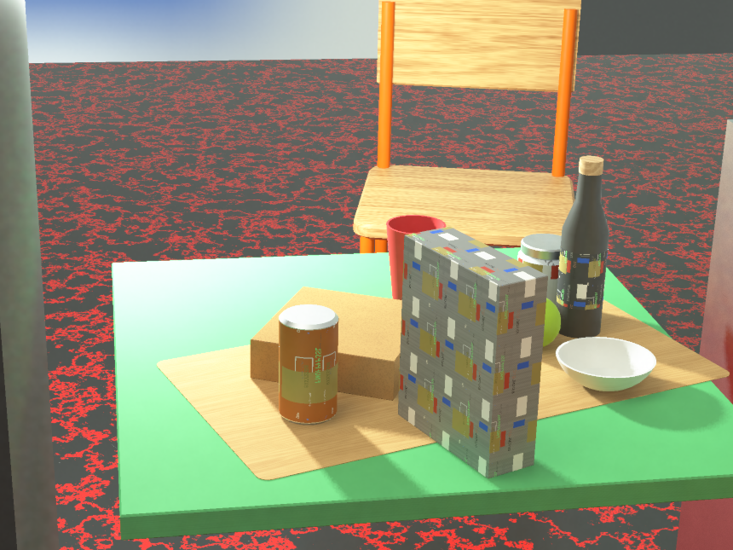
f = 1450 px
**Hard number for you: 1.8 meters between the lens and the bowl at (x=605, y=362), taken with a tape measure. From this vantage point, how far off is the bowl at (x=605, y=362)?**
1.8 meters.

